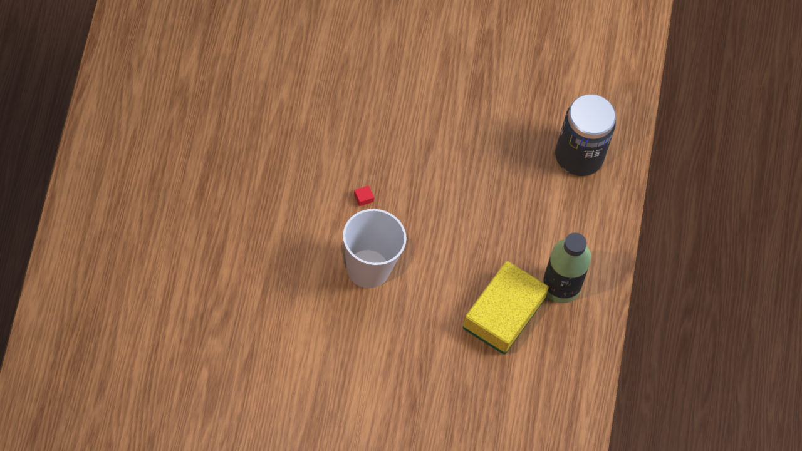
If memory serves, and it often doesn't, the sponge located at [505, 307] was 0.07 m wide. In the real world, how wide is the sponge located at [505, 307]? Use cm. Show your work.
Depth: about 410.0 cm
Edges: (483, 291), (527, 323)
Apparent size = sqrt((527 - 483)^2 + (323 - 291)^2) = 54 px
Focal length: about 2960 px
Physical size = depth * apparent size / focal length = 410.0 * 54 / 2960 = 7.5 cm
